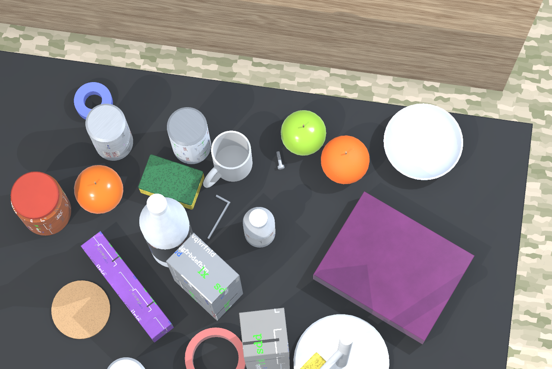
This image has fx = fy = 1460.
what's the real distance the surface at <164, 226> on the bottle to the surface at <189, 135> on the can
0.7 ft
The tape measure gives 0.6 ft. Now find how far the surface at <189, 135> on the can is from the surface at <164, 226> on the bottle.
0.6 ft
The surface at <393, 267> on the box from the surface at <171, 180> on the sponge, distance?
1.1 ft
